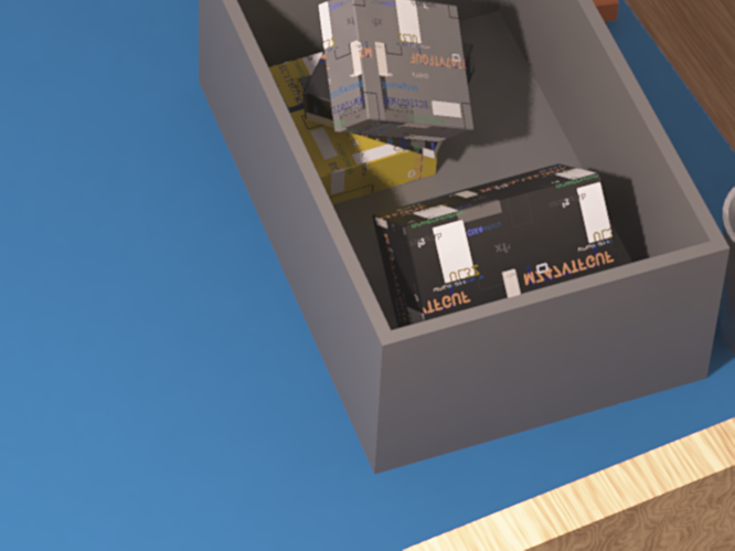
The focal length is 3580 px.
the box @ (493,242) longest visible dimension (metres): 0.13
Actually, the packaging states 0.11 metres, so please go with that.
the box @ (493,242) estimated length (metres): 0.11
